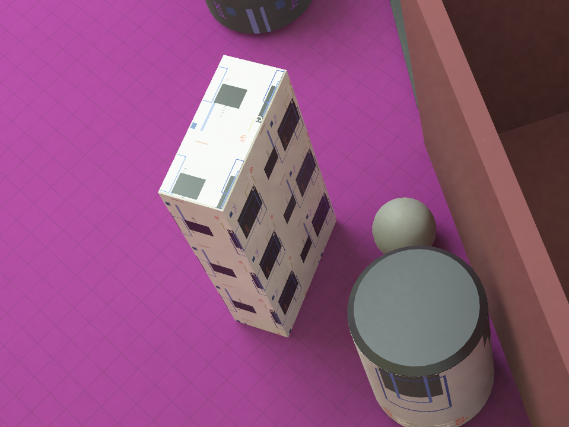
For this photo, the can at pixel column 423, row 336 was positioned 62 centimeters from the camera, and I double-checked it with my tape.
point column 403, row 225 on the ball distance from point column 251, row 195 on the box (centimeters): 13.5
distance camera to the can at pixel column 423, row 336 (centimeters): 62
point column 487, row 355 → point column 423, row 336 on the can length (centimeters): 5.3
